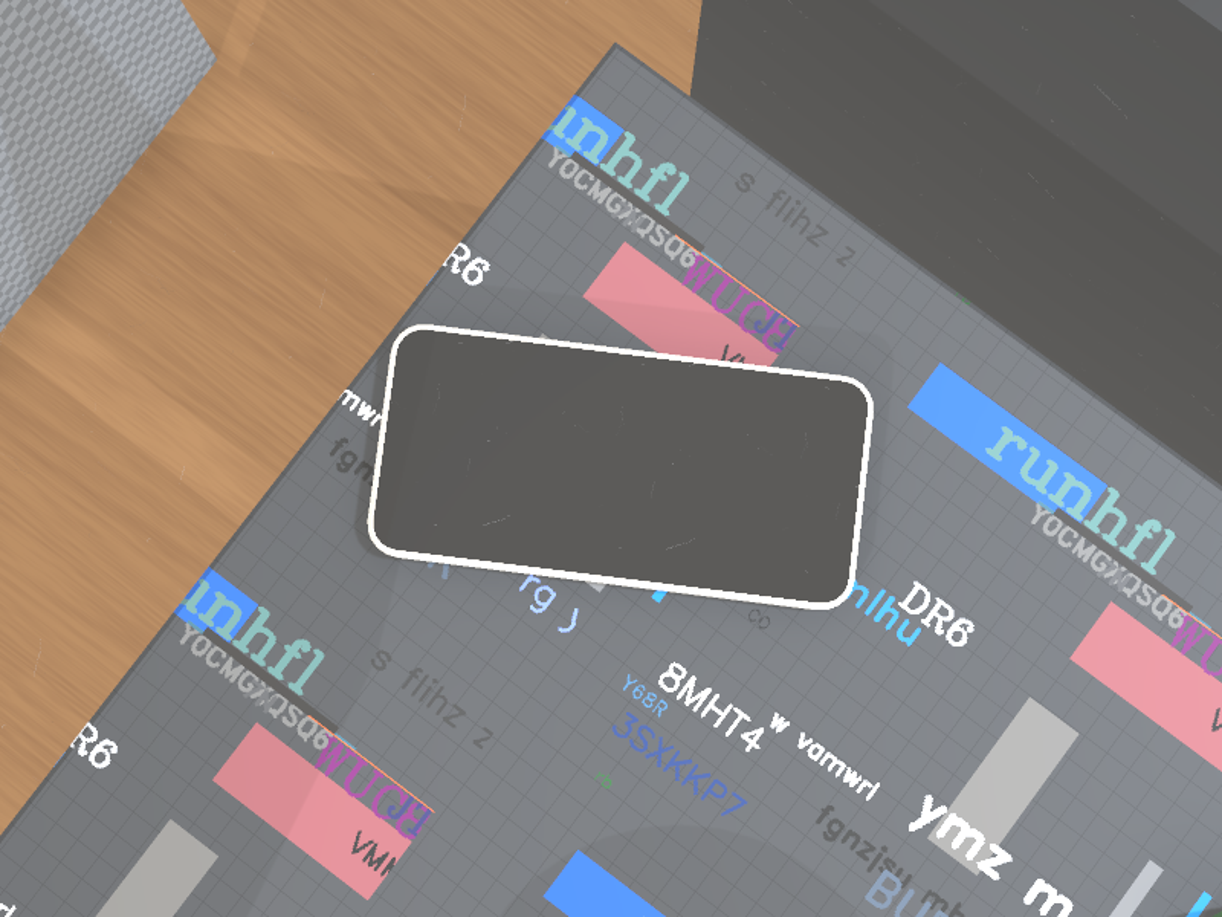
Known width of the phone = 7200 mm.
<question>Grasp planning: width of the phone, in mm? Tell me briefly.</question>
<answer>Roughly 76 mm. The 7200 mm figure must have the wrong number or unit.</answer>
